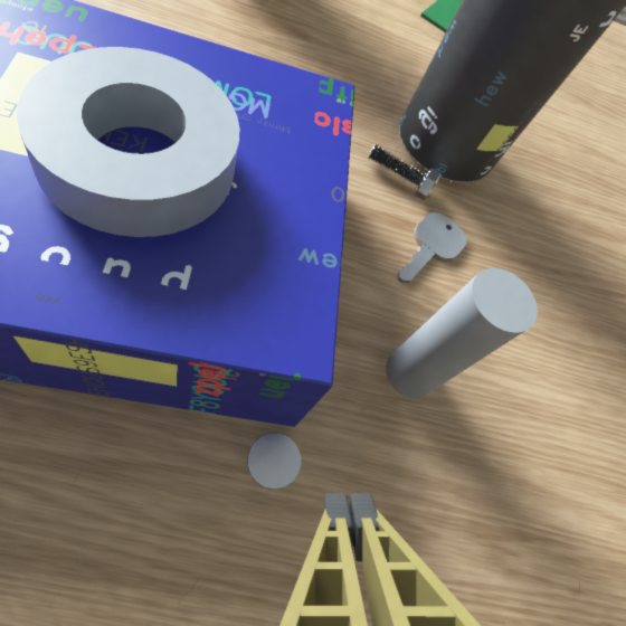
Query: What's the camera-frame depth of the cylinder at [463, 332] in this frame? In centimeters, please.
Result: 16.6 centimetres
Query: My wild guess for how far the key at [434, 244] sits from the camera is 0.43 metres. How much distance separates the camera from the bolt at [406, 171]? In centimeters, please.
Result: 27.2 centimetres
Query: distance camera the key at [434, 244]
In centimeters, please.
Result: 26.1 centimetres
